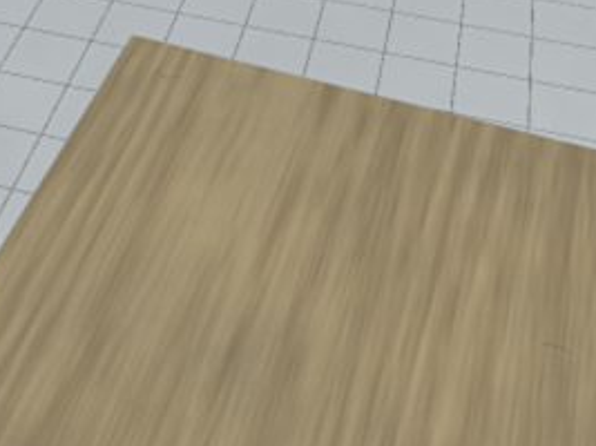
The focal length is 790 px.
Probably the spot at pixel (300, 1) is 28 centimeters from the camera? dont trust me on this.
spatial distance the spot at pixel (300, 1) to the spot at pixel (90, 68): 9 centimeters
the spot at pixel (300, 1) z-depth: 34 centimeters
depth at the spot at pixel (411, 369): 23 centimeters
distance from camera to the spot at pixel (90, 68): 29 centimeters
